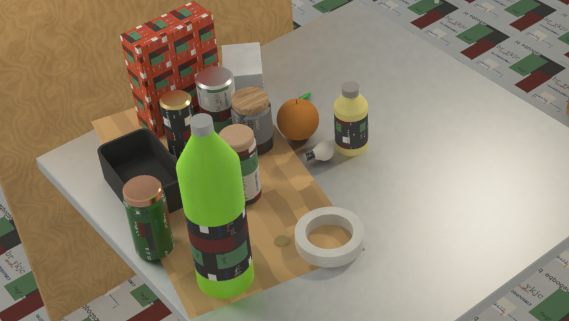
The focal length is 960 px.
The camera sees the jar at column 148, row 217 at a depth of 4.7 ft.
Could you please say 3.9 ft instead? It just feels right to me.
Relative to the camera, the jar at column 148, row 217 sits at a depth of 4.7 ft.
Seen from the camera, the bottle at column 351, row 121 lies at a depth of 5.3 ft.
